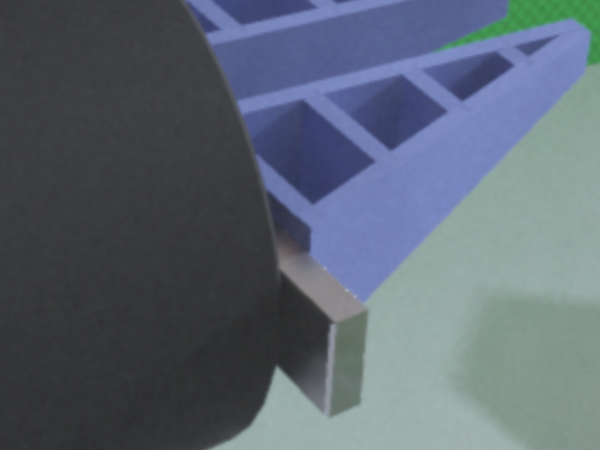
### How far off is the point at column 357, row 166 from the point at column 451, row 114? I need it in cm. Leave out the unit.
1.8

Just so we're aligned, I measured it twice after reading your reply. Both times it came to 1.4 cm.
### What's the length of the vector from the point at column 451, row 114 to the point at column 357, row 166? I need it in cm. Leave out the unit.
1.4

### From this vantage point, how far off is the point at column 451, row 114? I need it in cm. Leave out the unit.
24.3

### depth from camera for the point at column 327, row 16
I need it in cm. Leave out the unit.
25.8

